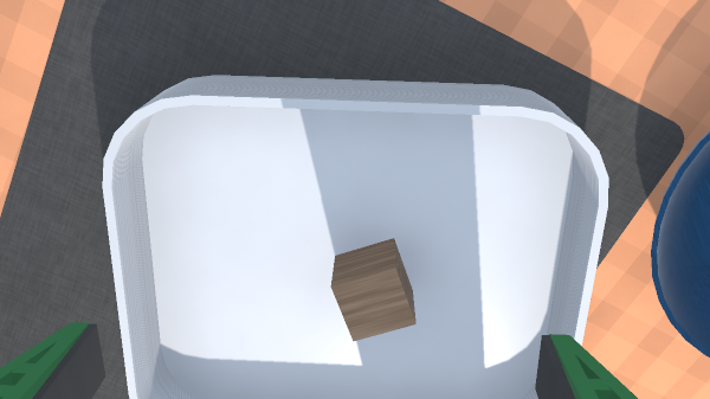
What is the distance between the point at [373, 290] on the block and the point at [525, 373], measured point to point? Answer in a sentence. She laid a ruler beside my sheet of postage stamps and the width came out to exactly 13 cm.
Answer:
A straight line from the point at [373, 290] on the block to the point at [525, 373] would be 13 cm long.
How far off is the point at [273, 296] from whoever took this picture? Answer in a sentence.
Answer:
Measured from the camera, the point at [273, 296] is 39.1 cm away.
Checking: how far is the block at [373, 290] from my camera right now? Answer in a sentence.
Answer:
In camera coordinates, the block at [373, 290] has a depth of 34.6 cm.
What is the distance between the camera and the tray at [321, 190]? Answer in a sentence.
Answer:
Measured from the camera, the tray at [321, 190] is 36.4 cm away.
